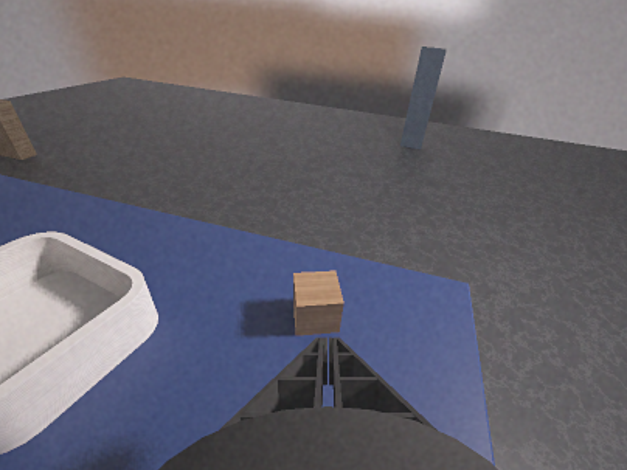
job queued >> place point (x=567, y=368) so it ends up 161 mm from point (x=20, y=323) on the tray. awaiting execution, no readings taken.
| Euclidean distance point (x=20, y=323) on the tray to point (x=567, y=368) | 1698 mm |
